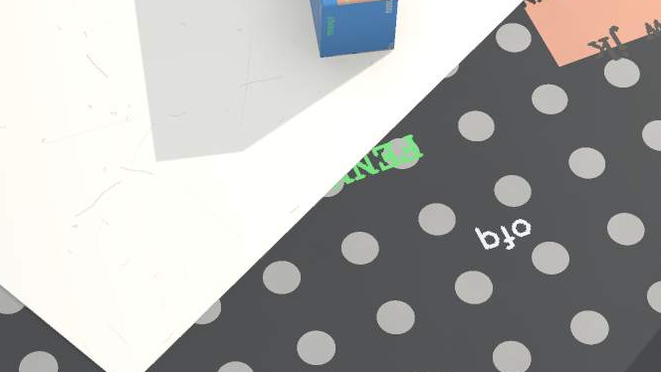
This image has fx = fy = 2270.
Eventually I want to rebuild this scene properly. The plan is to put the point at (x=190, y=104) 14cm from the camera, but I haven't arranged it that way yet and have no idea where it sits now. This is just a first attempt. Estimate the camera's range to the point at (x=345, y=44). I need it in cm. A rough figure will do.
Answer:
114
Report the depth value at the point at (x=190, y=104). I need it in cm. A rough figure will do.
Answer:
114
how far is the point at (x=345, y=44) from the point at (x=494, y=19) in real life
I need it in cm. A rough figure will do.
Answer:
8
